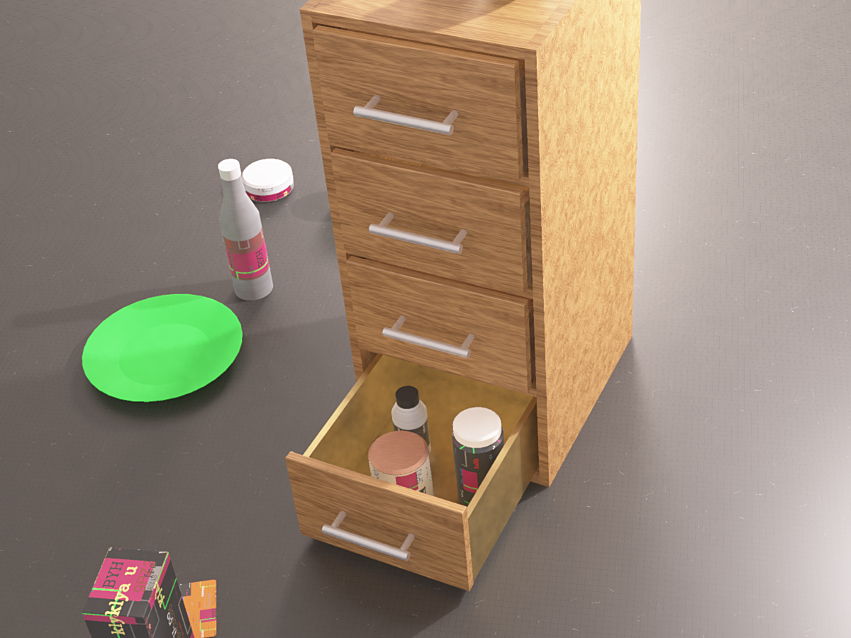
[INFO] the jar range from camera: 1.67 meters.
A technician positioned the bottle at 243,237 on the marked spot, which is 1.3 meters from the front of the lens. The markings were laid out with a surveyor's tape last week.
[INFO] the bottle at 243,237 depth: 1.3 meters.
